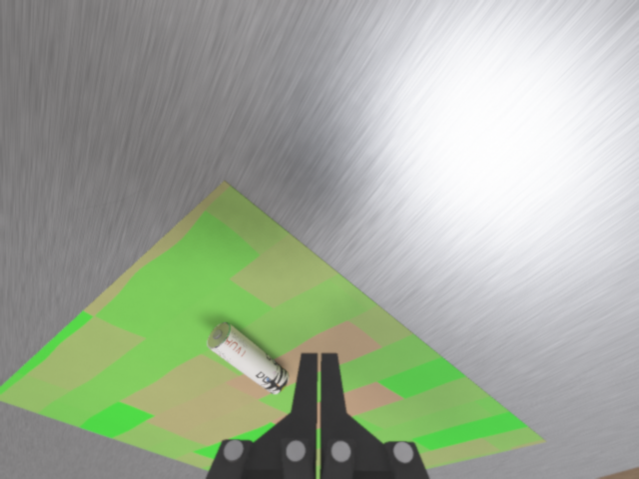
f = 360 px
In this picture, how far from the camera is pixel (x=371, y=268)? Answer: 152 mm.
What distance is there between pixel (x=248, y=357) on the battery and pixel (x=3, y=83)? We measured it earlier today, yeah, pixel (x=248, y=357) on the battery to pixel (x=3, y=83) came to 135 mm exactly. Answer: 135 mm.
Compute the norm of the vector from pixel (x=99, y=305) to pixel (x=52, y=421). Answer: 164 mm.
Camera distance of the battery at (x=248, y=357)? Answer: 174 mm.
